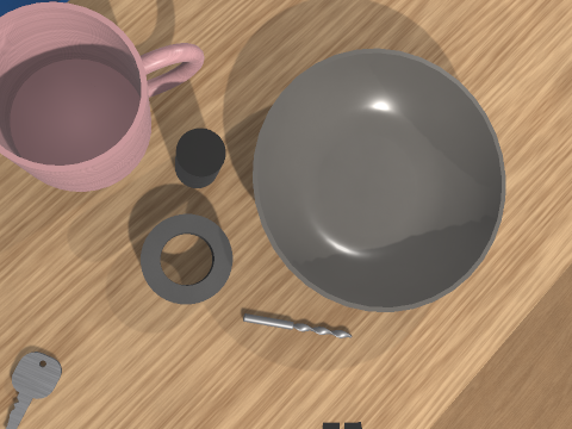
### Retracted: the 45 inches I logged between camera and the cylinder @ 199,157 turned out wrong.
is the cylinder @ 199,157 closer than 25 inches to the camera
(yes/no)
yes

